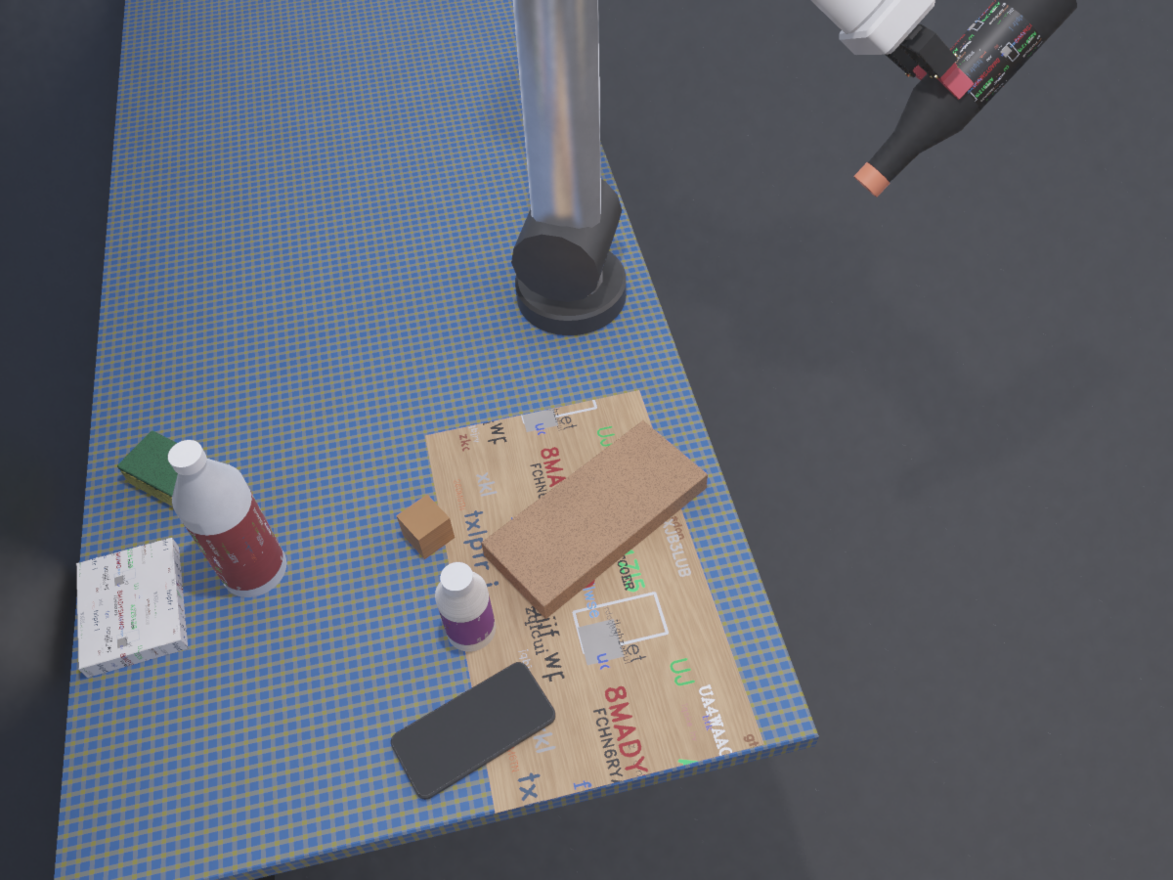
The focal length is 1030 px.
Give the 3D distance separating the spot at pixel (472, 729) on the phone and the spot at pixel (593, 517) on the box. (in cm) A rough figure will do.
~25 centimeters.
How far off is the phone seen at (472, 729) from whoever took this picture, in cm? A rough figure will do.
~97 centimeters.
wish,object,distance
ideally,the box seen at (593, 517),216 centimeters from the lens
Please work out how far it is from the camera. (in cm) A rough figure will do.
~109 centimeters.
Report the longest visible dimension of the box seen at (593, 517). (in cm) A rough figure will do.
~24 centimeters.
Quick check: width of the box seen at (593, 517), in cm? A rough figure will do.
~11 centimeters.
